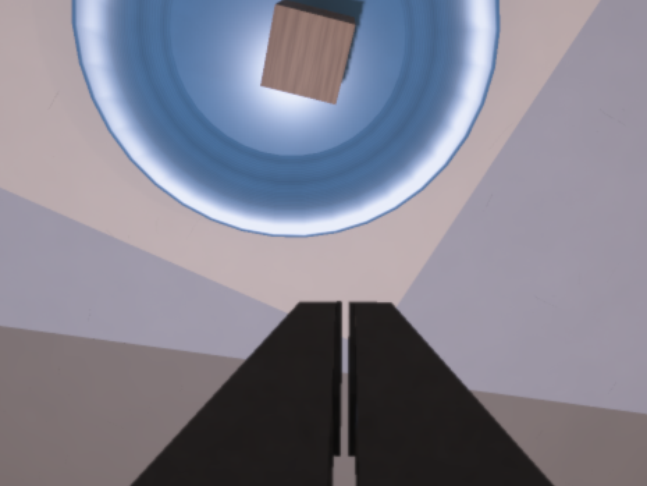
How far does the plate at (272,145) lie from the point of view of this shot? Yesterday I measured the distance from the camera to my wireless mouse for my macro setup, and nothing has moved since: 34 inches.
16.1 inches

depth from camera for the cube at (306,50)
13.2 inches

